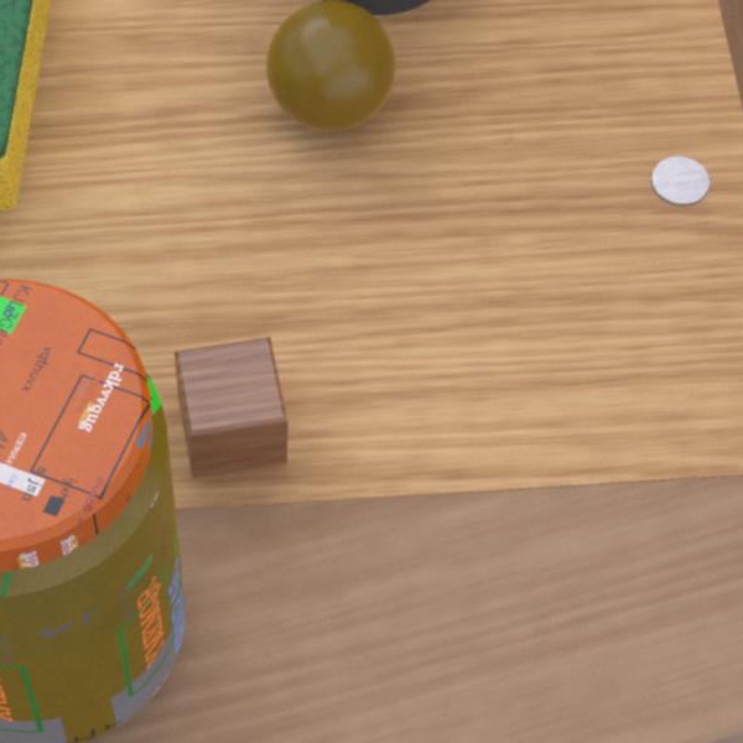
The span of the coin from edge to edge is 0.02 m.
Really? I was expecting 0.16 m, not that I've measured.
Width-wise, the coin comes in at 0.02 m.
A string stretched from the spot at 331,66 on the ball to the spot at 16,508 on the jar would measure 0.24 m.
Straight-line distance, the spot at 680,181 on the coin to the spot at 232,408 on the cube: 0.18 m.
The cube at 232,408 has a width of 0.03 m.
